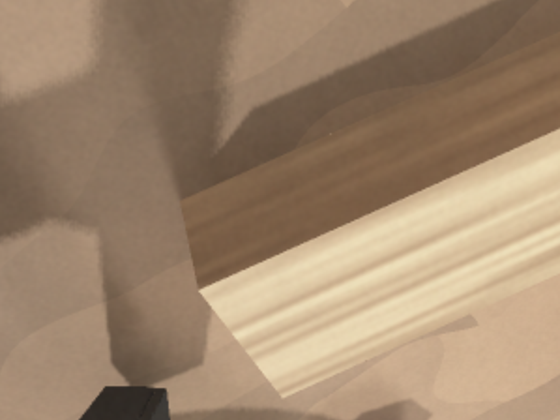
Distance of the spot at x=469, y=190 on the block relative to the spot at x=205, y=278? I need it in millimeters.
30
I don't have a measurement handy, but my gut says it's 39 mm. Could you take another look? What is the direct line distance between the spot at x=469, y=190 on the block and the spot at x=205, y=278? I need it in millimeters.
30
